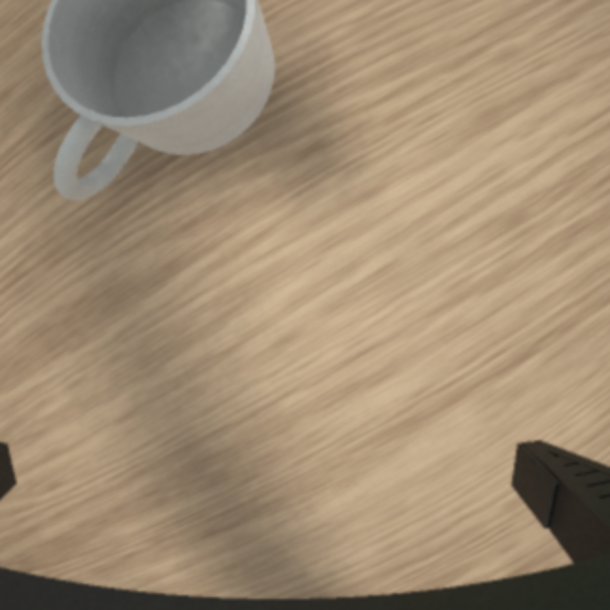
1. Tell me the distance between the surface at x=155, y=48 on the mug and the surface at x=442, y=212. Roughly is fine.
7in
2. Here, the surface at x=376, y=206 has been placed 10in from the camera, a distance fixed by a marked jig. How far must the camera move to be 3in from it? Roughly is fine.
7in
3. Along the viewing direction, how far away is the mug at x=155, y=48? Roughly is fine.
9in
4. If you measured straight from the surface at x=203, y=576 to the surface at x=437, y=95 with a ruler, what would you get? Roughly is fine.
13in
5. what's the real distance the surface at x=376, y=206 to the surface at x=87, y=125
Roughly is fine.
6in
